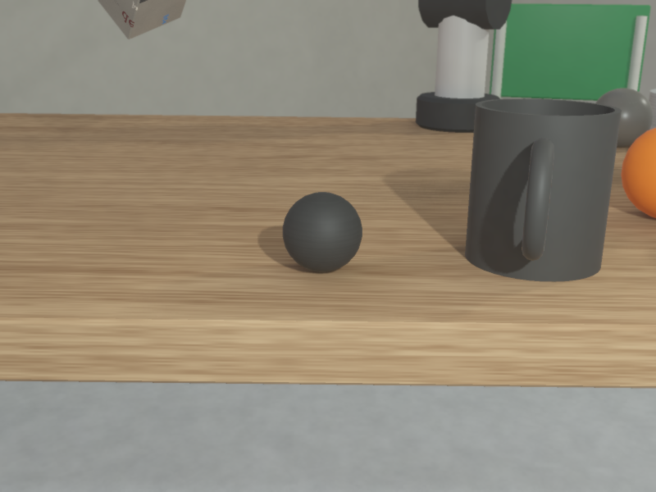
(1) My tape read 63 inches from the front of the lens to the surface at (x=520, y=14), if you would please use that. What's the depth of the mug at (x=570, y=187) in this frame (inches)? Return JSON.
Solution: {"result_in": 10.2}
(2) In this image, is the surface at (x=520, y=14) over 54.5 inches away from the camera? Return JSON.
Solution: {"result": true}
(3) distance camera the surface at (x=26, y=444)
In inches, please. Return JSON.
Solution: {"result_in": 43.2}
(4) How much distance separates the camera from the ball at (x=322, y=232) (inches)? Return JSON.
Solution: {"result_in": 10.3}
